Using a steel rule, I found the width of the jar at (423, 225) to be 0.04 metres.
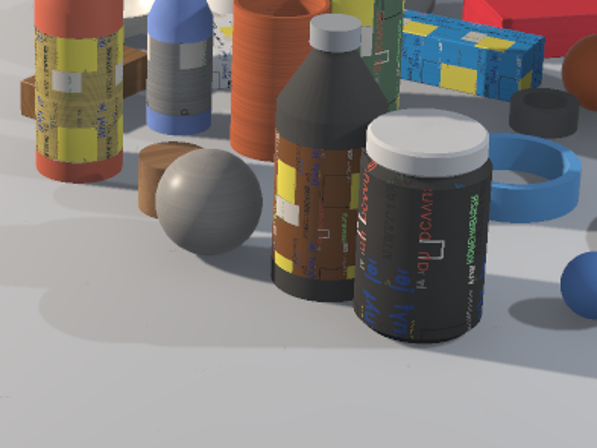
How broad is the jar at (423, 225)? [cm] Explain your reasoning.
Physical span = 4.0 cm (from the question)
No estimate is needed, so the answer is 4.0 cm.
